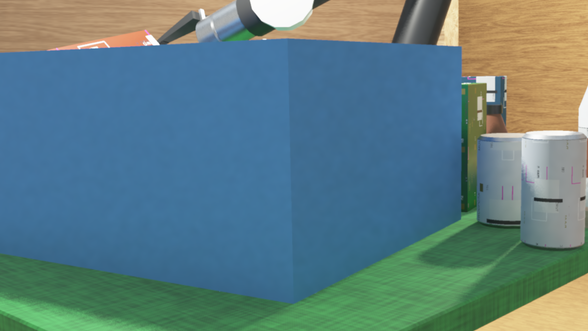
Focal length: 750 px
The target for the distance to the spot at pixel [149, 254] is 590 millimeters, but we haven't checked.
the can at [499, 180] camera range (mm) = 896
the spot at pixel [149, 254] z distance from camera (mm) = 715
